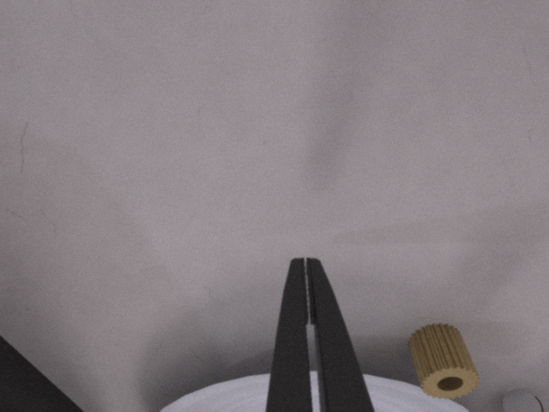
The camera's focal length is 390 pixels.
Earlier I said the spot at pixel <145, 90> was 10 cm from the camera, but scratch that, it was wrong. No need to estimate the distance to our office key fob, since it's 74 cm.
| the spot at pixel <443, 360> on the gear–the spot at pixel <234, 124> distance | 13.2 cm |
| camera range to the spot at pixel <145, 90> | 12.3 cm |
